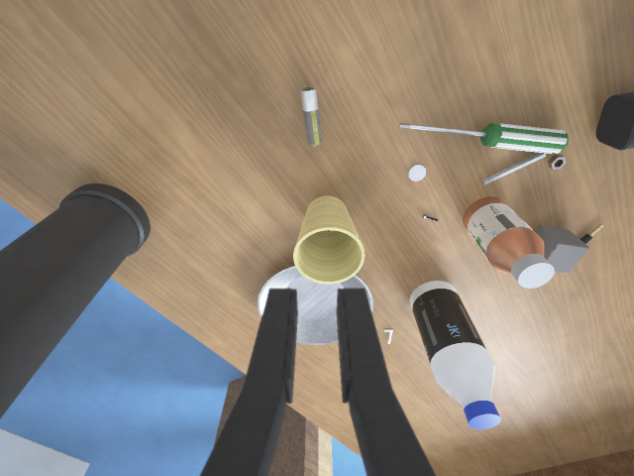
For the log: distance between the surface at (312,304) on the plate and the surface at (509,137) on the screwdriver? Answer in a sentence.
The distance is about 0.305 m.
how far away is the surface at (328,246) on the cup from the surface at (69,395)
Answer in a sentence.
My estimate is 2.537 m.
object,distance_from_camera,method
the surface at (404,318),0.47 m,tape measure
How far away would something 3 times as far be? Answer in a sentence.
That would be 1.41 m.
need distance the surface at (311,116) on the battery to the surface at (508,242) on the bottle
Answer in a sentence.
I get 0.219 m.
